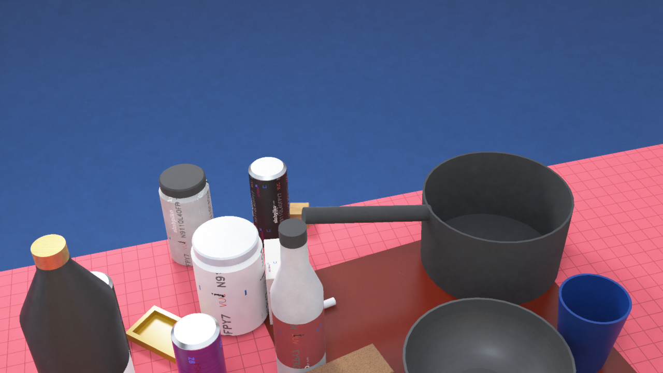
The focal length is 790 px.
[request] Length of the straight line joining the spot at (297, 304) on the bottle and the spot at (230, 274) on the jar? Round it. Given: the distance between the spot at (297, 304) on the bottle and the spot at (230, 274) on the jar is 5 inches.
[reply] 5 inches
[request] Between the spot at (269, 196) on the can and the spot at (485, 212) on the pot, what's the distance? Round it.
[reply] 14 inches
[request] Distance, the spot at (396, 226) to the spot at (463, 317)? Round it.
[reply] 10 inches
